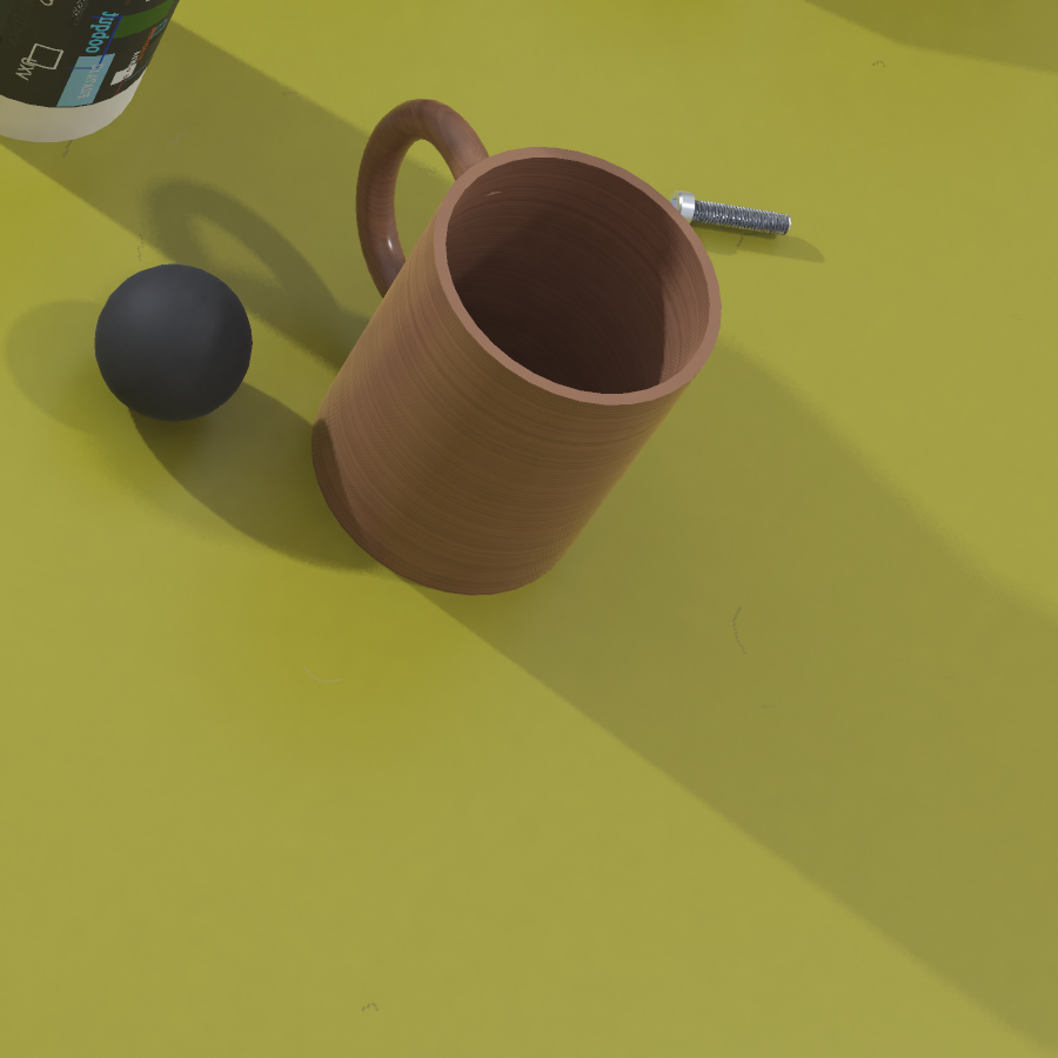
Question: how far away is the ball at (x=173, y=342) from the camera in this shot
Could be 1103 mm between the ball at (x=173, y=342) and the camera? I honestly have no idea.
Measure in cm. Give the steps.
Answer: True size ~ 3.7 cm
Opposite edges: (103, 308), (242, 377)
Apparent size = sqrt((242 - 103)**2 + (377 - 308)**2) = 155 px
Focal length ~ 4060 px
Depth = focal length * true size / apparent size = 4060 * 3.7 / 155 = 96.9 cm
